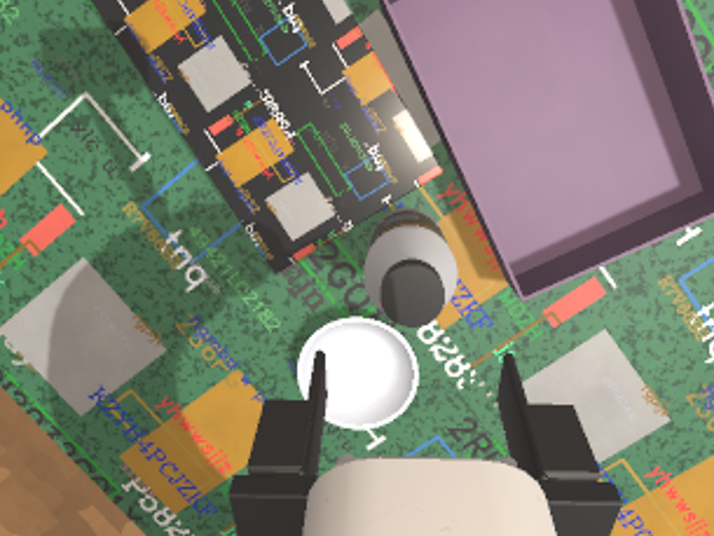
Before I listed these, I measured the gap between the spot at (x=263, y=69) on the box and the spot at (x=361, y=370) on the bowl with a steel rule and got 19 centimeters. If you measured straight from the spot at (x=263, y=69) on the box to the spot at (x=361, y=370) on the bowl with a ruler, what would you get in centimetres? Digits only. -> 19
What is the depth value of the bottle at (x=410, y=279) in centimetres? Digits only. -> 22.1
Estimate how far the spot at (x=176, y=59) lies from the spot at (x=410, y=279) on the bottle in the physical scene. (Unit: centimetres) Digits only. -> 16
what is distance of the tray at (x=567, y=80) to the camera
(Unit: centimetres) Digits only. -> 29.6
